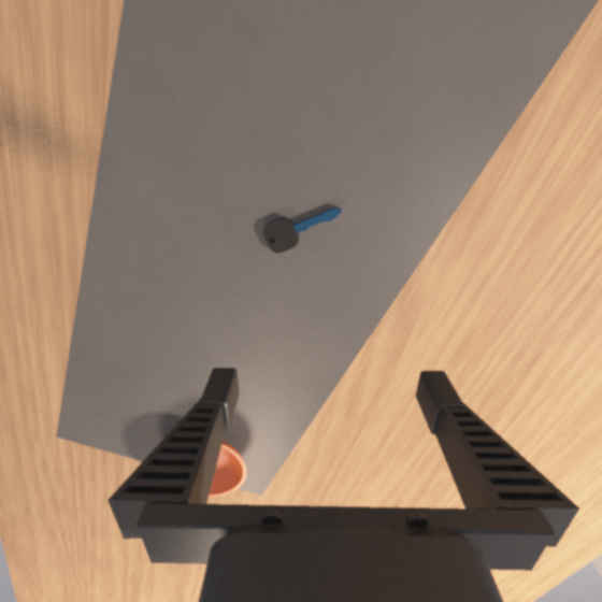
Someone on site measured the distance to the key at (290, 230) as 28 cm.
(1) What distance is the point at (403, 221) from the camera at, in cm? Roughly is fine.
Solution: 28
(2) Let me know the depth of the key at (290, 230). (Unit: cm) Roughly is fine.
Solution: 28
